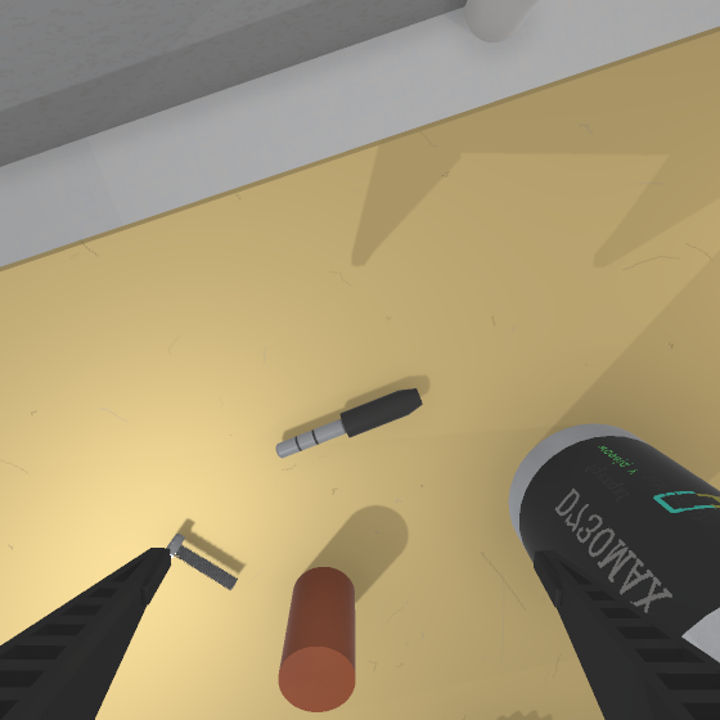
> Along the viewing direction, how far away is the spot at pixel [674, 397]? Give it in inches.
8.6 inches
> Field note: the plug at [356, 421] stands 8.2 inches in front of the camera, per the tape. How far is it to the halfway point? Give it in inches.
4.1 inches
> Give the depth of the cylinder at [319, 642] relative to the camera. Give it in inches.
7.4 inches
